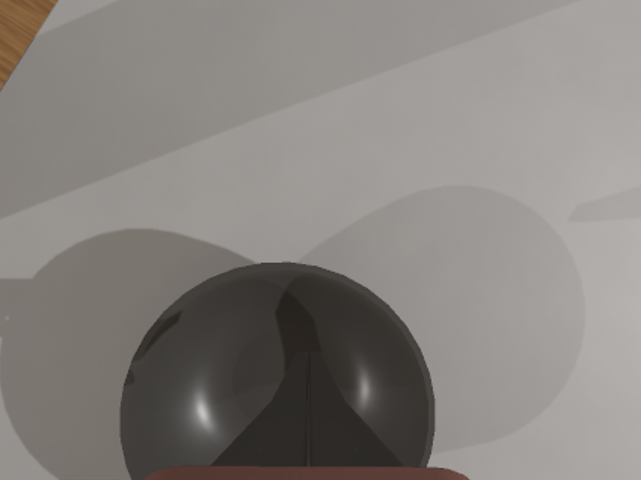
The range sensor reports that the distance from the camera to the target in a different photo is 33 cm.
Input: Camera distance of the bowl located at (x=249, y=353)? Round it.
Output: 24 cm
